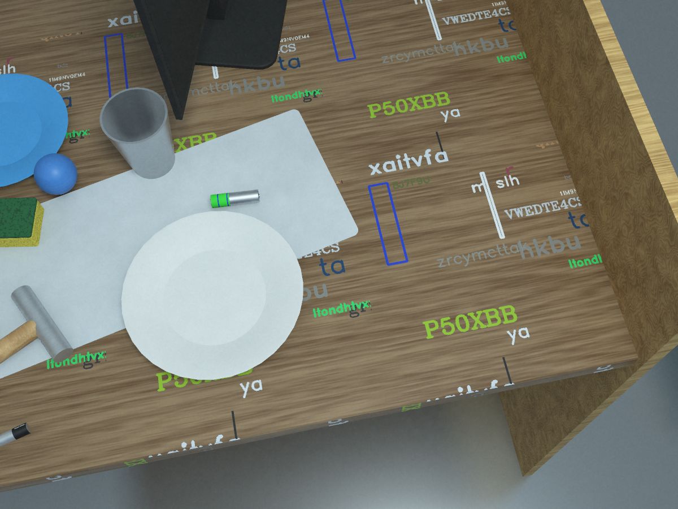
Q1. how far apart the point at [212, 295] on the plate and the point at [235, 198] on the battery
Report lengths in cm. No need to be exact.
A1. 14 centimeters.

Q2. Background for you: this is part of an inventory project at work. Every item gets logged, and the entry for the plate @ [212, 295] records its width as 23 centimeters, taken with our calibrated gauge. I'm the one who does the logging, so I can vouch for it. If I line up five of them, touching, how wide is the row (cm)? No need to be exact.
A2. 115 centimeters.

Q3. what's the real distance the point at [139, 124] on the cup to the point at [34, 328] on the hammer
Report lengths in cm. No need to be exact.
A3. 31 centimeters.

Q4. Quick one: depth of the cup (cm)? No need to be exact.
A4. 110 centimeters.

